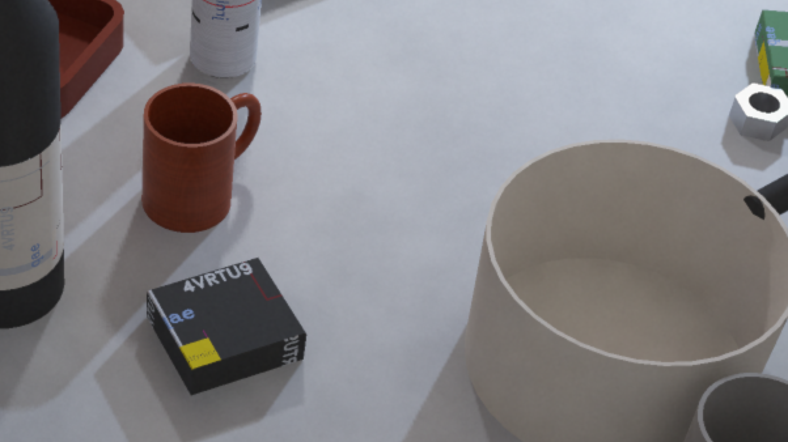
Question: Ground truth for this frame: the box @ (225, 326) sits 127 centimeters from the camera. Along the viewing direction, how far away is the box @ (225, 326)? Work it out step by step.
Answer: Depth = 127.0 cm (as stated)
There's nothing to calculate: the depth is 127.0 cm.
